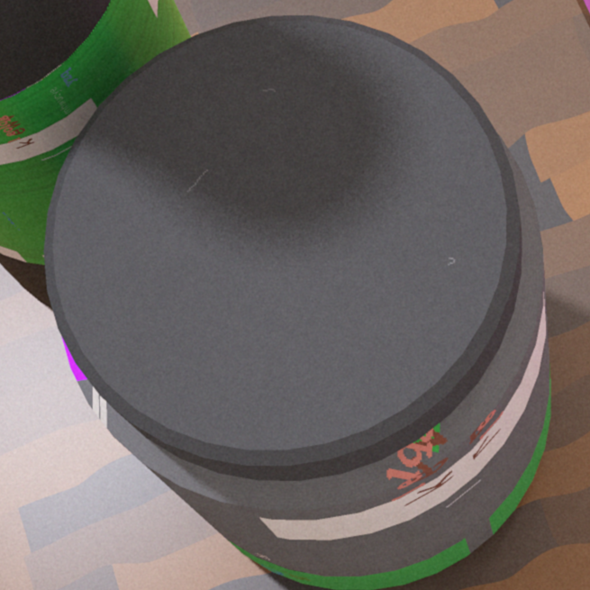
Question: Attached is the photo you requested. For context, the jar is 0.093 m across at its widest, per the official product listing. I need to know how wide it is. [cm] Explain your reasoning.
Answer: Physical size = 9.3 cm, as given
Answer: 9.3 cm
